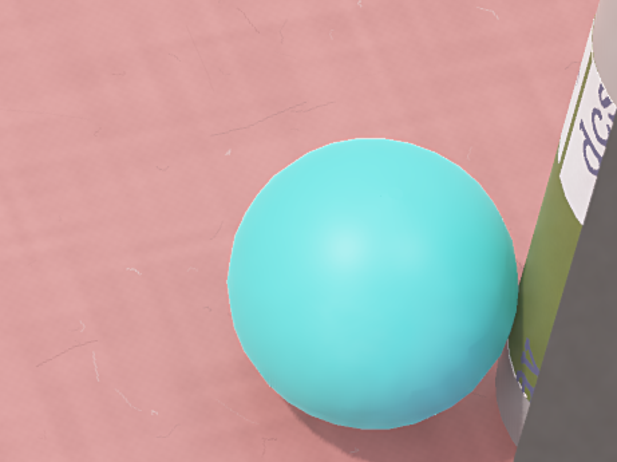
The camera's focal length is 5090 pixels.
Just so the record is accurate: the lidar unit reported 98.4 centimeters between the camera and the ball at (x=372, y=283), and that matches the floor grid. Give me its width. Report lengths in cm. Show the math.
Distance from the camera: about 98.4 cm (as stated)
Edge pixels: (230, 260), (515, 307)
Span in the image = sqrt((515 - 230)^2 + (307 - 260)^2) = 289 px
Real span = distance from the camera * span in the image / focal length = 98.4 * 289 / 5090 = 5.6 cm
